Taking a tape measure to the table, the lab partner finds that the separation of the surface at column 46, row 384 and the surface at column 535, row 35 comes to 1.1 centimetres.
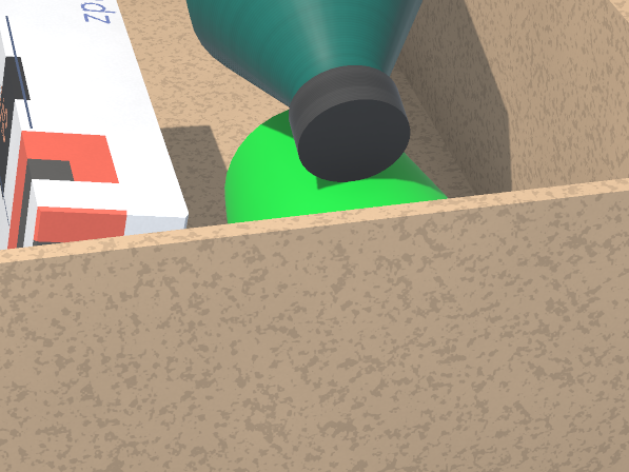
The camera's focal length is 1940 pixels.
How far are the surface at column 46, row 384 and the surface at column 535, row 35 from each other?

It looks closer to 21.9 centimetres, so I'd double-check that 1.1 centimetres.

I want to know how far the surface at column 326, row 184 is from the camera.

51.7 centimetres

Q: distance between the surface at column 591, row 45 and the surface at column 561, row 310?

11.5 centimetres

